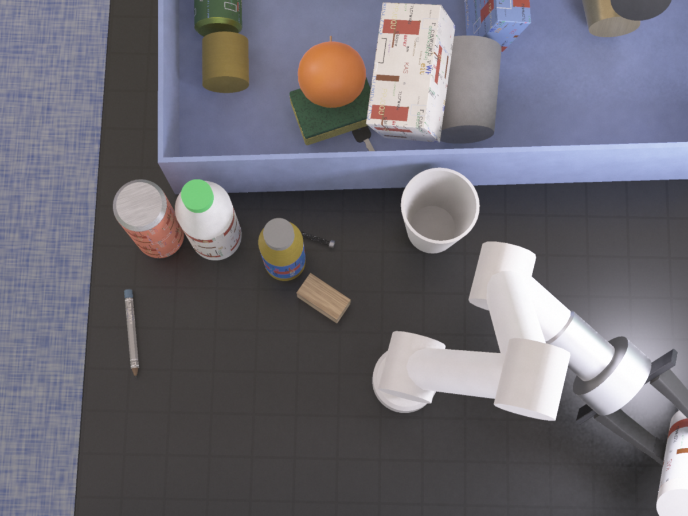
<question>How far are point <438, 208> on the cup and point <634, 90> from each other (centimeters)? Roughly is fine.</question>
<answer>That's roughly 26 cm.</answer>
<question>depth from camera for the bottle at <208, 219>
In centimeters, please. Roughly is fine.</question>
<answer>Its depth is about 108 cm.</answer>
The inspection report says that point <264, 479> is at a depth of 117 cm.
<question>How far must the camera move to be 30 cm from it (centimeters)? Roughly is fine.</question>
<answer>That comes to 87 cm.</answer>
